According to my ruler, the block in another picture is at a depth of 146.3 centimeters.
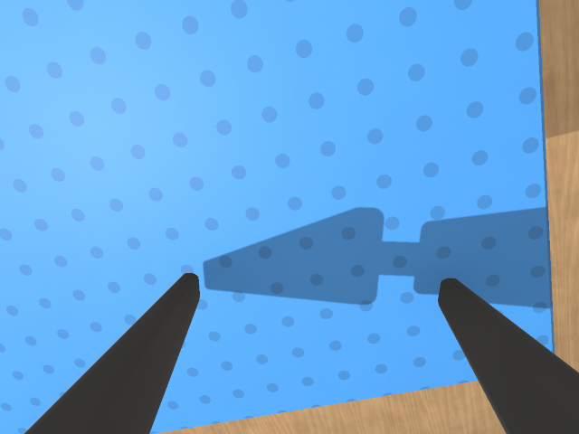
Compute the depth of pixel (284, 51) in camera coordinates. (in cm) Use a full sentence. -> Pixel (284, 51) sits 11.9 centimeters from the camera.
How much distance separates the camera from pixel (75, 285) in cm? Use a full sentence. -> Measured from the camera, pixel (75, 285) is 15.5 centimeters away.
